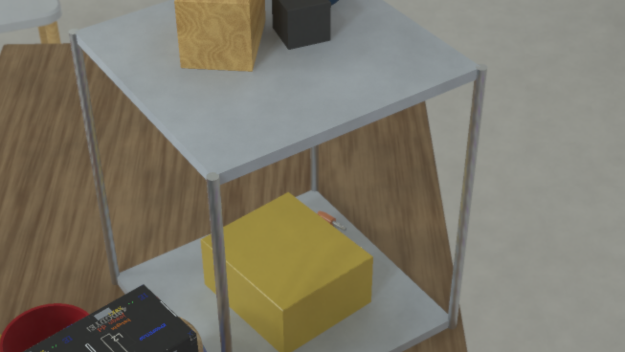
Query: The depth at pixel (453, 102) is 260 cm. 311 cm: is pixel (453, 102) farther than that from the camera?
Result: No.
